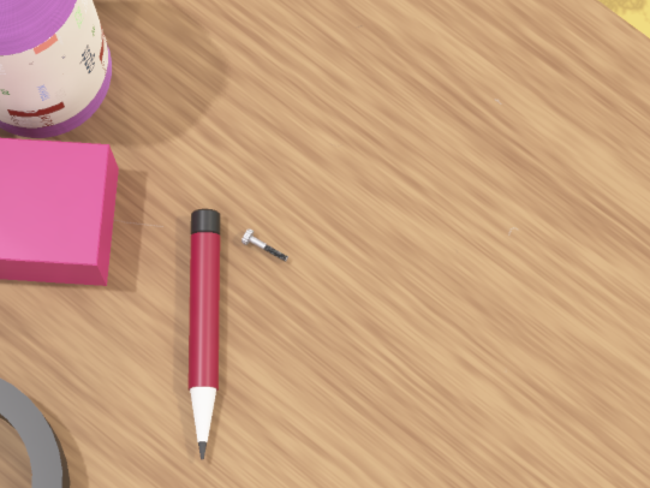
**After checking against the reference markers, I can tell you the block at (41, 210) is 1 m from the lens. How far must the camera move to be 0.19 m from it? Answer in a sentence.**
Going by the figure you gave, it's 0.81 m.

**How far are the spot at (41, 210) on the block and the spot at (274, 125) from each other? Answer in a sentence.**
Measured in 3D, the distance from the spot at (41, 210) on the block to the spot at (274, 125) is 0.115 m.

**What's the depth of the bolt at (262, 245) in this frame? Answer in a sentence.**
The camera depth at the bolt at (262, 245) is 1.025 m.

